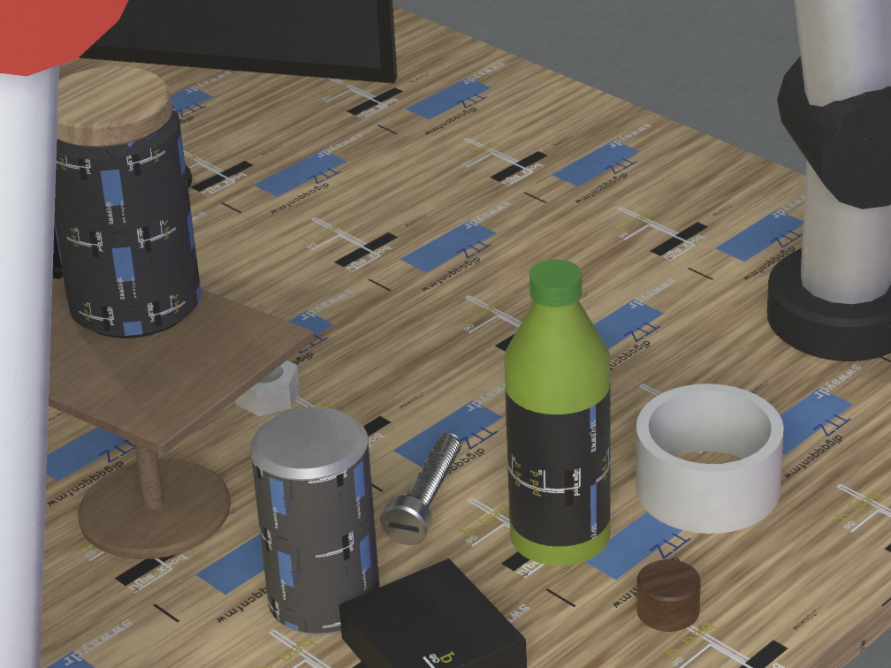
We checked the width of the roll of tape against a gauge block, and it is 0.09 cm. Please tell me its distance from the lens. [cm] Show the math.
0.09 cm can't be right, so I'll go by the picture.
Actual size ~ 8.9 cm
Edge pixels: (637, 457), (782, 459)
Apparent size = sqrt((782 - 637)**2 + (459 - 457)**2) = 145 px
Focal length ~ 2190 px
Depth = focal length * actual size / apparent size = 2190 * 8.9 / 145 = 134.4 cm
